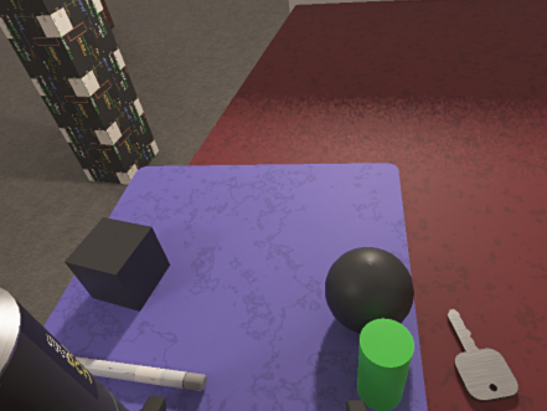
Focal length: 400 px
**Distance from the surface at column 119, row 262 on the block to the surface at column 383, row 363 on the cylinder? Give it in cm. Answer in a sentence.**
A string stretched from the surface at column 383, row 363 on the cylinder to the surface at column 119, row 262 on the block would measure 16.7 cm.

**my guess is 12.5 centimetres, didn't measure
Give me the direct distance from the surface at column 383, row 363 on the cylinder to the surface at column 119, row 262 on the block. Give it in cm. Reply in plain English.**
Straight-line distance, the surface at column 383, row 363 on the cylinder to the surface at column 119, row 262 on the block: 16.7 cm.

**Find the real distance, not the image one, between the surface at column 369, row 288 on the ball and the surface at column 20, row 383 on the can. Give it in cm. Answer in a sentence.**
A string stretched from the surface at column 369, row 288 on the ball to the surface at column 20, row 383 on the can would measure 15.5 cm.

